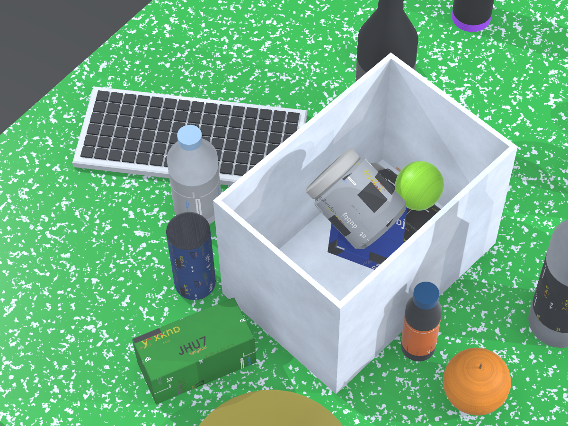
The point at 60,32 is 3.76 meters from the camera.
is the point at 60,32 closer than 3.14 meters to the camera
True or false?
false
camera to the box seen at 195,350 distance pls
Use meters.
2.05
